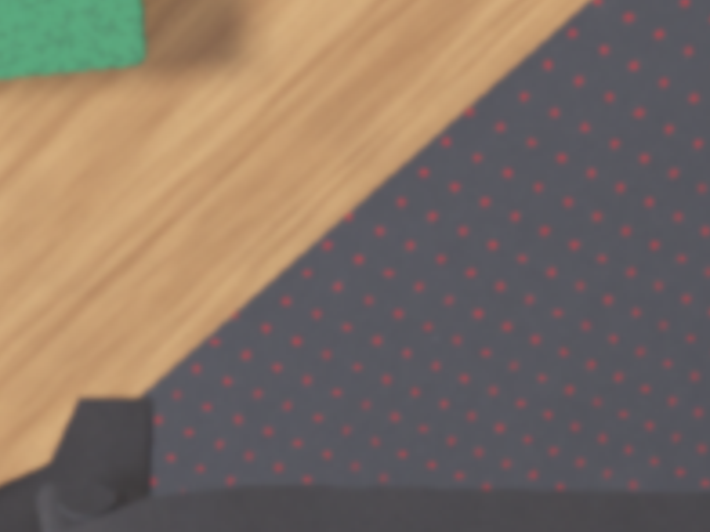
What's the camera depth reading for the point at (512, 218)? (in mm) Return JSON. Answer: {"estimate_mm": 507}
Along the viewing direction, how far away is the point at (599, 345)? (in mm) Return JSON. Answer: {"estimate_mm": 541}
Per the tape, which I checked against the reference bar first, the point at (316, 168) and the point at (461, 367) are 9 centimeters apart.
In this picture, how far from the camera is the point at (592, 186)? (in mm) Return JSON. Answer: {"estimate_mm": 514}
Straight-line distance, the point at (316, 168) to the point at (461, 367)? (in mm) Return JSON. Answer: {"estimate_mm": 90}
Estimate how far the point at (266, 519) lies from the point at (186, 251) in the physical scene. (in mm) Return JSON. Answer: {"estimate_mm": 403}
